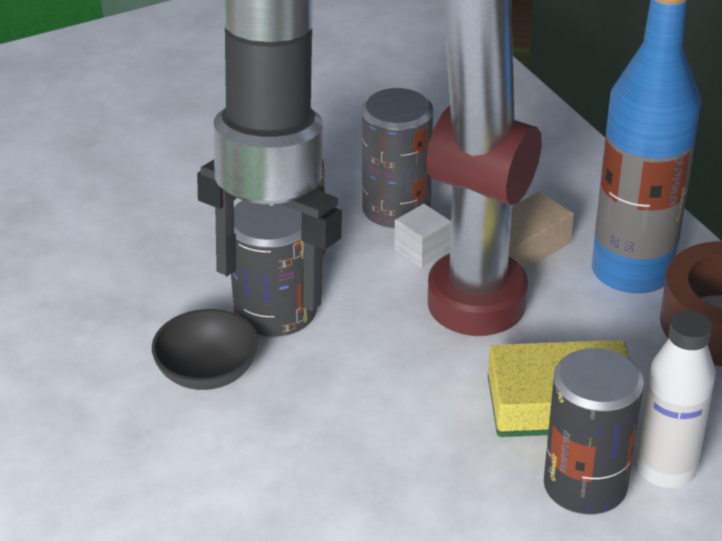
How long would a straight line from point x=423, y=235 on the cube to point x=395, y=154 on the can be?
Roughly 79mm.
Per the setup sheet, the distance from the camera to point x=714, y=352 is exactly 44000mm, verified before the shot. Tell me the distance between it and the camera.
That 44000mm doesn't fit this picture. I'd estimate 1314mm.
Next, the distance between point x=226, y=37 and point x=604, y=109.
Roughly 1174mm.
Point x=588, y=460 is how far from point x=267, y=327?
Roughly 328mm.
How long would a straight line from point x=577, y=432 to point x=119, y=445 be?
Roughly 376mm.
